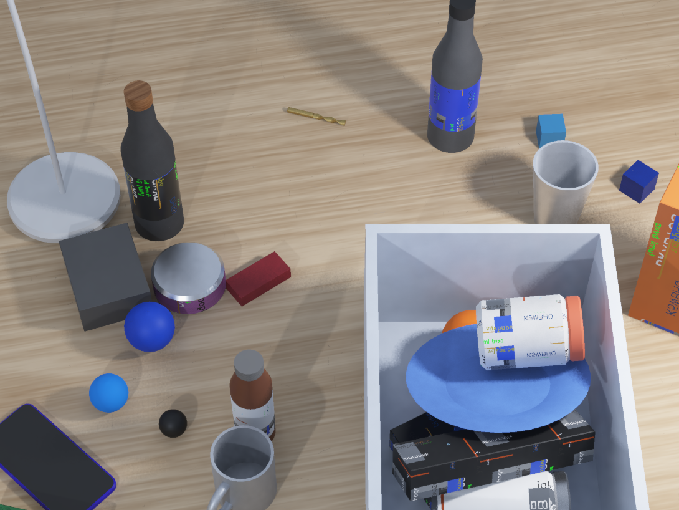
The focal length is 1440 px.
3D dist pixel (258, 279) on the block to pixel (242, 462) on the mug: 0.23 m
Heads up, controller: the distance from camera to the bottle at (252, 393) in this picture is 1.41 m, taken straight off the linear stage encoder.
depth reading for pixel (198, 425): 1.51 m
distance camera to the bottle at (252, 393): 1.41 m
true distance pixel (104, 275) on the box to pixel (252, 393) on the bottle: 0.26 m
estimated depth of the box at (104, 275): 1.57 m
